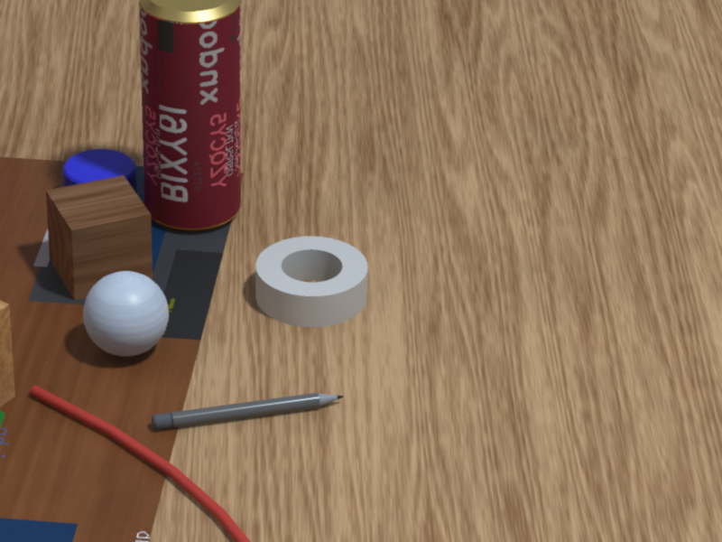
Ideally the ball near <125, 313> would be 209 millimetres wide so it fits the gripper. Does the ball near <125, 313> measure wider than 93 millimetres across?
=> No.
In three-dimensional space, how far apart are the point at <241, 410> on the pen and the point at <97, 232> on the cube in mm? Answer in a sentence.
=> Measured point to point, the point at <241, 410> on the pen and the point at <97, 232> on the cube are 138 millimetres apart.
